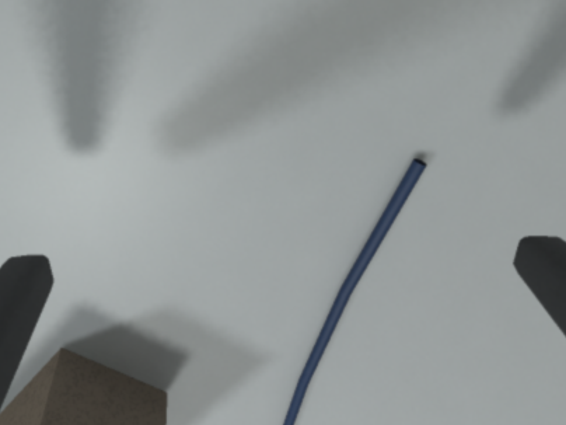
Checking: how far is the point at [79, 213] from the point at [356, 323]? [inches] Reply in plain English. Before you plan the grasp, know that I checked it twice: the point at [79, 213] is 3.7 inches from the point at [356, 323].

The stated value is 3.7 inches.

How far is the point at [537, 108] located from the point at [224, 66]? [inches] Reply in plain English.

I get 3.2 inches.

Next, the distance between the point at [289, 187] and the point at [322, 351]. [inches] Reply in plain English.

I get 2.5 inches.

